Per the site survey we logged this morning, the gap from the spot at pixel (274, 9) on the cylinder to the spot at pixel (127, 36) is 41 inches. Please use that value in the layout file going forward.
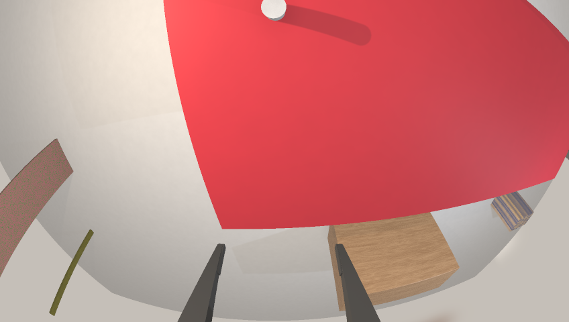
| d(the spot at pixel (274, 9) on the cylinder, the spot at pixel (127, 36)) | 41 inches |
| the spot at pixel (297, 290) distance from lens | 89 inches |
